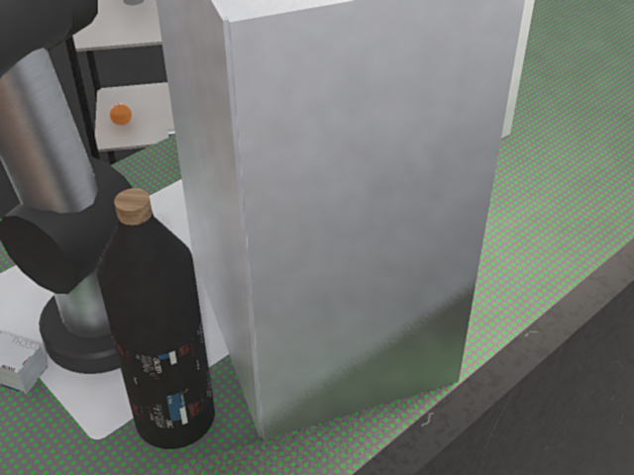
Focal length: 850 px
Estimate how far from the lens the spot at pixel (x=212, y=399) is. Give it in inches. approximately 36.1 inches
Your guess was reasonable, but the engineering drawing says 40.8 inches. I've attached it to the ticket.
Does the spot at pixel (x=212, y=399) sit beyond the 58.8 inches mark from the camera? no
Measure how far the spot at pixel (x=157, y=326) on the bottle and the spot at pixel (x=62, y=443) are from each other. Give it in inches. approximately 10.4 inches
